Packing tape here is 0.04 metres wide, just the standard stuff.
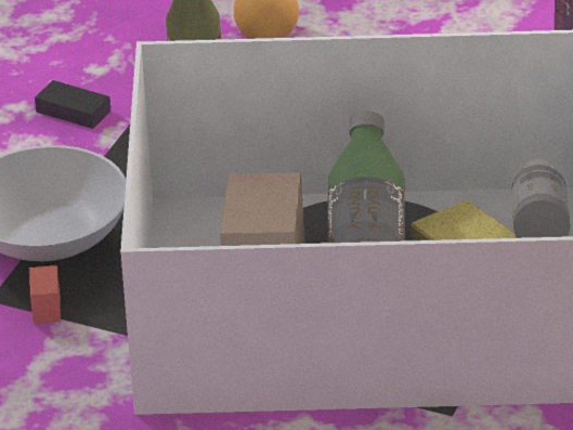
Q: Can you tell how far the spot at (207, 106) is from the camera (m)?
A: approx. 3.03 metres
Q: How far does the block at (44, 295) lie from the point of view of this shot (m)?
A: approx. 2.94 metres
